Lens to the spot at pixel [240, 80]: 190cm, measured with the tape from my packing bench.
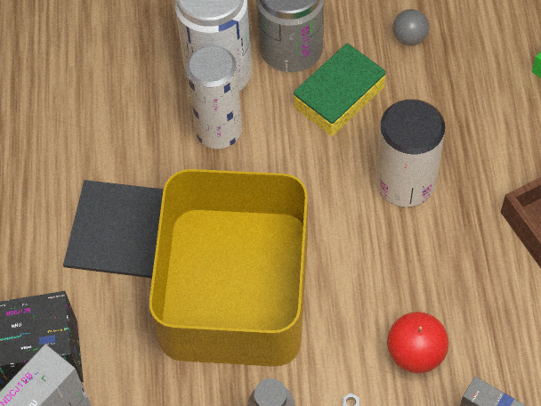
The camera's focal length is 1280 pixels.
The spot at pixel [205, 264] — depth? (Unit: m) About 1.79 metres
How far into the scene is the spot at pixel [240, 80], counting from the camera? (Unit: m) 1.9 metres
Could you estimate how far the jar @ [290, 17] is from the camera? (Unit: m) About 1.82 metres
